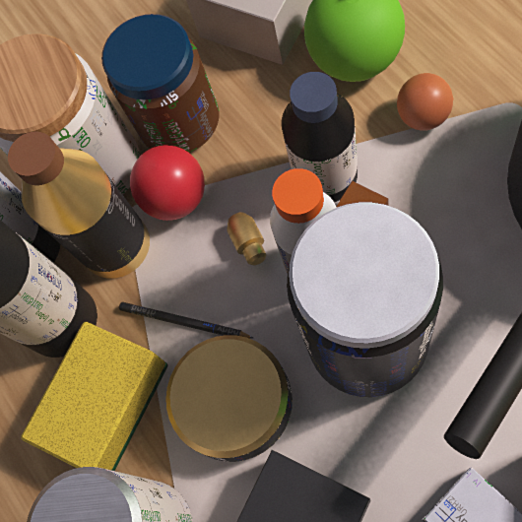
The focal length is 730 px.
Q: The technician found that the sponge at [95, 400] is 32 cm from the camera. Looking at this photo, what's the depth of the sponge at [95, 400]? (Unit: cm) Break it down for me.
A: Depth ≈ 32.0 cm (given)
There's nothing to calculate: the depth is 32.0 cm.
